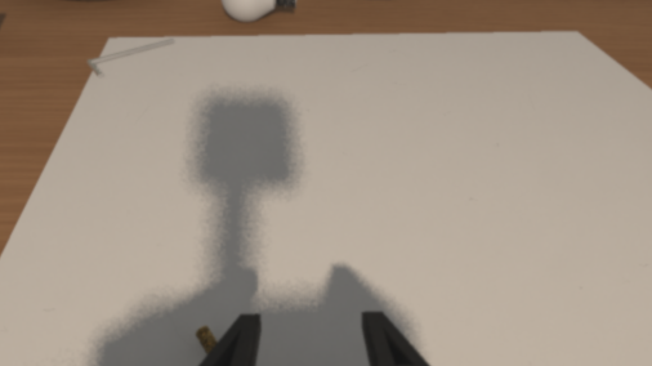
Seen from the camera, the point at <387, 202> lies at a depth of 20.4 centimetres.
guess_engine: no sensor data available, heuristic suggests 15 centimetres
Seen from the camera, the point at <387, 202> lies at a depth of 20.4 centimetres.
